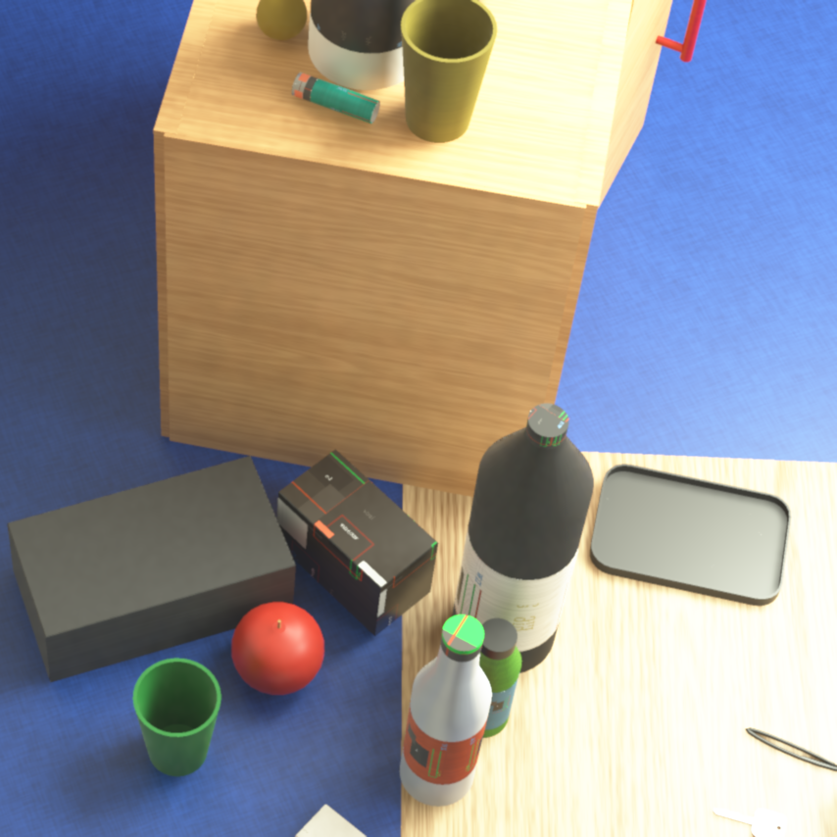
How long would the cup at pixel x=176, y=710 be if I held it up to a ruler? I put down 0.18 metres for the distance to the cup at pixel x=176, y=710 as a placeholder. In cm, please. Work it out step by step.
Depth ≈ 185.3 cm
Edges: (176, 659), (176, 775)
Size in pixels = 775 − 659 = 116 px
Focal length ≈ 2330 px
Actual size = depth × size in pixels / focal length = 185.3 × 116 / 2330 = 9.2 cm
